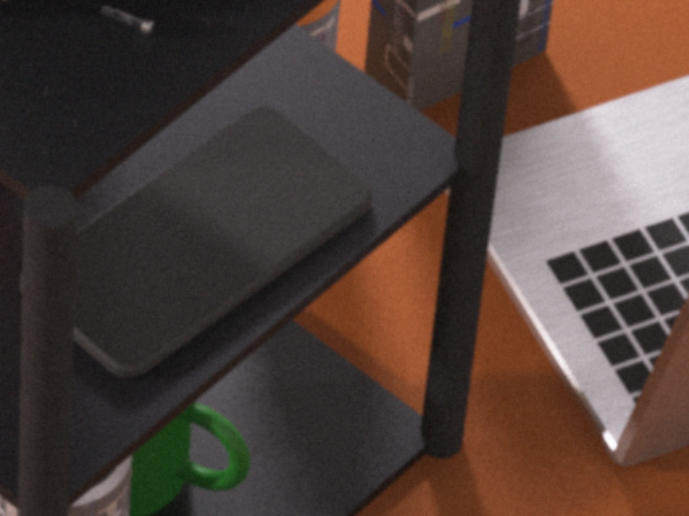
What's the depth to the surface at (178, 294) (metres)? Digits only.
2.29

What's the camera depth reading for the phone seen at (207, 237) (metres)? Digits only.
2.31

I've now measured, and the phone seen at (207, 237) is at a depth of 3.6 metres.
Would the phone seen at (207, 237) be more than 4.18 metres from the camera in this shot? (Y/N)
N.

